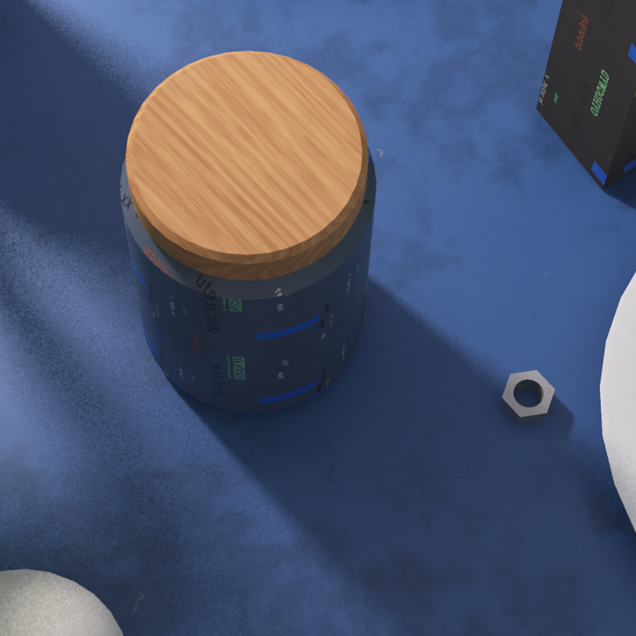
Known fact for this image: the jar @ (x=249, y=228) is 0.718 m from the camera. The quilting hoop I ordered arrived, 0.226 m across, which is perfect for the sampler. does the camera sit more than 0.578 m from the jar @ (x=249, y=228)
Yes
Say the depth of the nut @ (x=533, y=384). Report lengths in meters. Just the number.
0.857
